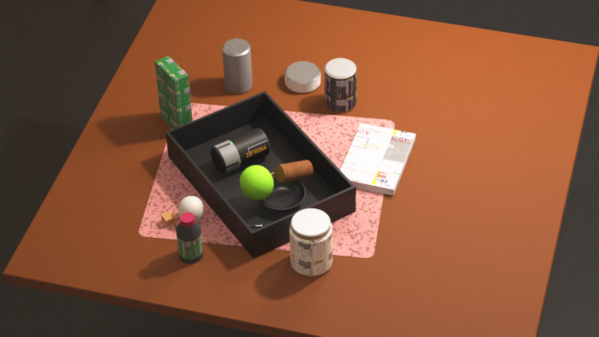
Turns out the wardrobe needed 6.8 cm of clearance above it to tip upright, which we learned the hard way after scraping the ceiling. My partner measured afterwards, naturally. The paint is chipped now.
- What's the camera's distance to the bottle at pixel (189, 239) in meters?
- 3.28 m.
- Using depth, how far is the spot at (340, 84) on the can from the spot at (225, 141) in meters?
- 0.31 m.
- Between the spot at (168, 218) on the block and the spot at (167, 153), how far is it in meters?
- 0.23 m.
